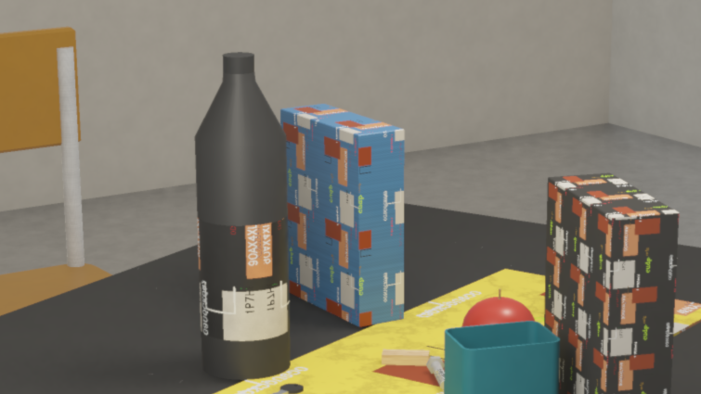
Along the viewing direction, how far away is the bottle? About 1.88 meters.
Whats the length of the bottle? 0.32 meters or so.
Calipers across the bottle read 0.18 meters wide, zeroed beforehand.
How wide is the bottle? 0.18 meters
